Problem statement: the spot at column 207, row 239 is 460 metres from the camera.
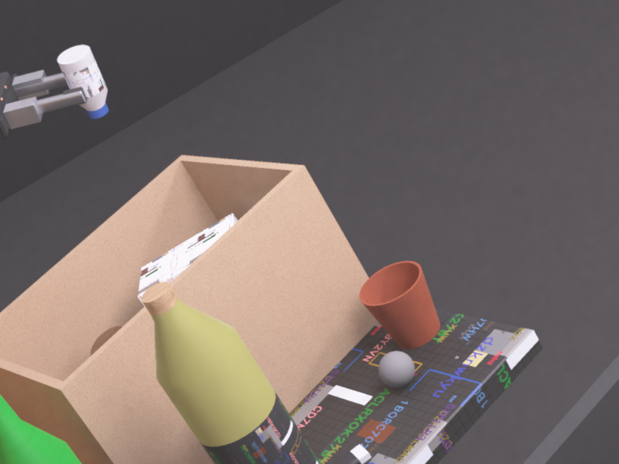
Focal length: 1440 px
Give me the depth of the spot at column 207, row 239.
It looks closer to 1.67 metres, so I'd double-check that 460 metres.
